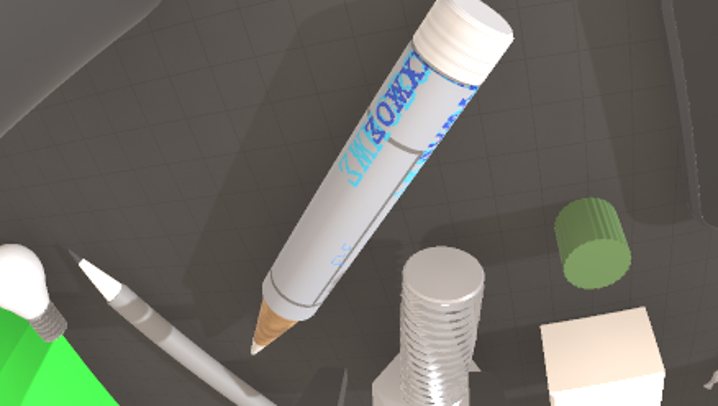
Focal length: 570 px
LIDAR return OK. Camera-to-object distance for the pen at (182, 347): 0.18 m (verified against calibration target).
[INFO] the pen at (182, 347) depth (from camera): 0.18 m
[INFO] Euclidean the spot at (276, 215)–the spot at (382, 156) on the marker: 0.04 m
